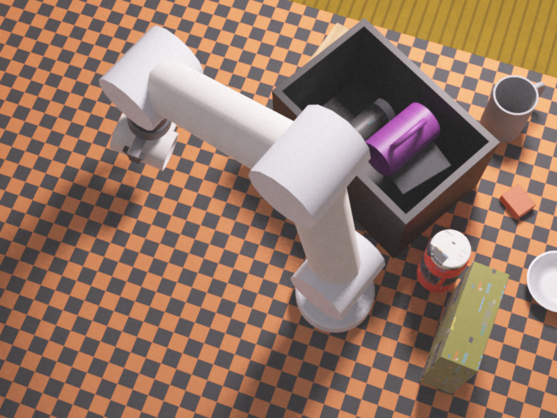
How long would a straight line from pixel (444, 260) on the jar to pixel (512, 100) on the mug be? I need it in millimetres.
377 millimeters.
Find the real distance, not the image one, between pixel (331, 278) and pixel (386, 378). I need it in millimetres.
245 millimeters.
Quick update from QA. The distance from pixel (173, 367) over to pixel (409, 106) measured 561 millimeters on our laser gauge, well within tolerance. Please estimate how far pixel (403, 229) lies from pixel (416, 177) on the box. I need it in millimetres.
119 millimeters.
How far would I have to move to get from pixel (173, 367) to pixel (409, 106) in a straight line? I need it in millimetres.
561 millimeters.
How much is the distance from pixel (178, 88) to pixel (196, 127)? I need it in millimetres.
59 millimeters.
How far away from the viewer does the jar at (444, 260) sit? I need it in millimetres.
1216 millimeters.
